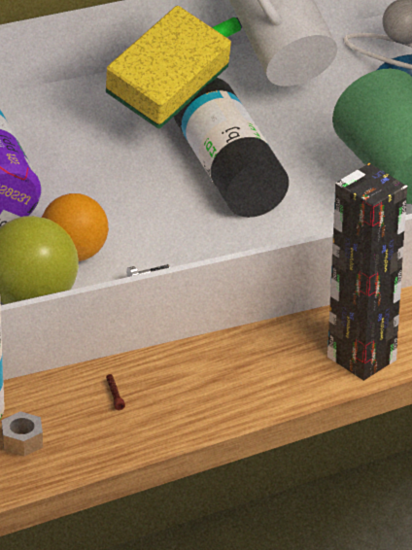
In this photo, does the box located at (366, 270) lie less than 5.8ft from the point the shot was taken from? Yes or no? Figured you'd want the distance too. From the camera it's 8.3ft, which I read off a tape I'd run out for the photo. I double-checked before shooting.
No
